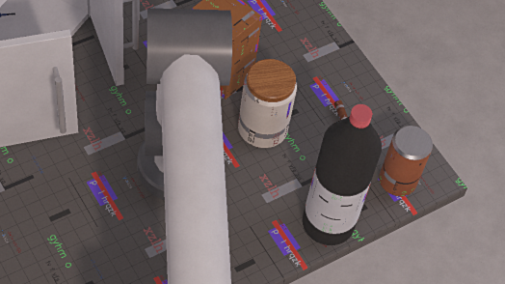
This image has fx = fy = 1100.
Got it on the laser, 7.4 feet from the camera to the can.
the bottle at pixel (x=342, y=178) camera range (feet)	6.8
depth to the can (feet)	7.4
